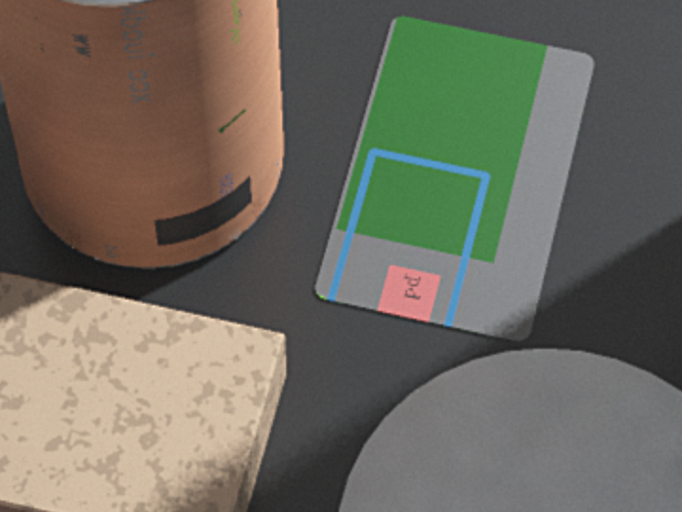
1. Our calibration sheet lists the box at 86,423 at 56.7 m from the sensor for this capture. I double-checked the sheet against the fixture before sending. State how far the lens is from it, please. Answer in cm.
About 56.7cm, going by the photo. Is 56.7 m a typo?
